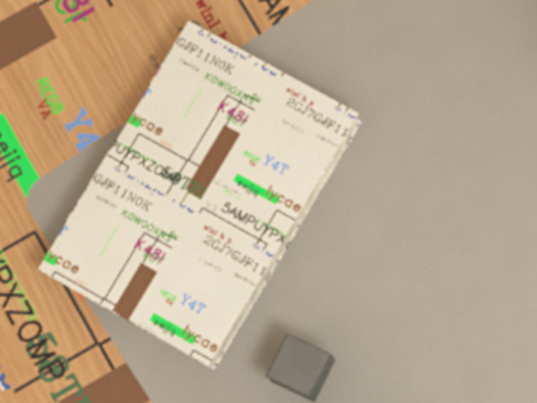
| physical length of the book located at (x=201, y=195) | 0.2 m |
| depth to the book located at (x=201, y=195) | 1.3 m |
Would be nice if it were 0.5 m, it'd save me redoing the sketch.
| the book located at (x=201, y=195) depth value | 1.3 m |
